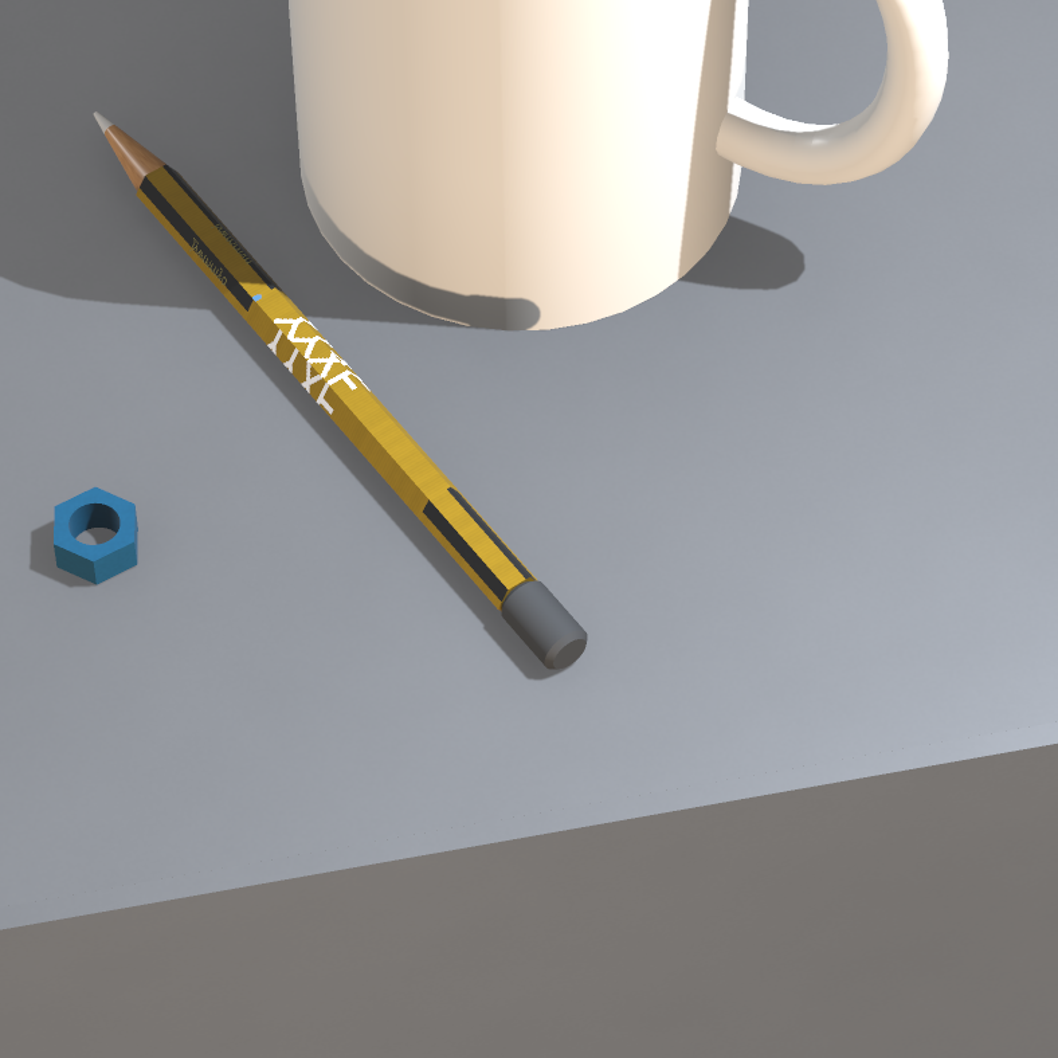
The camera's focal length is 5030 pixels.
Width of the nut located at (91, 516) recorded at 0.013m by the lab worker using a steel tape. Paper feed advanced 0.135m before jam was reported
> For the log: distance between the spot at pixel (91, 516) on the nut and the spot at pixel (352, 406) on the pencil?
It comes to 0.045m.
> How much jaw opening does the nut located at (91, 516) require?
0.013m wide.
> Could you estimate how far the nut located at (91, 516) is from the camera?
That's 0.797m.
